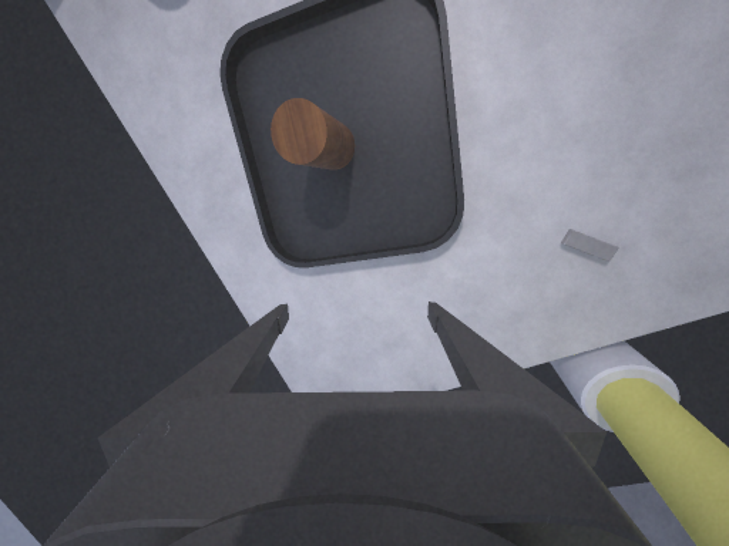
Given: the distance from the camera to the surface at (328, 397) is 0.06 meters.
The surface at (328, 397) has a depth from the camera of 0.06 meters.
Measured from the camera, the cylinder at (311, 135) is 0.23 meters away.
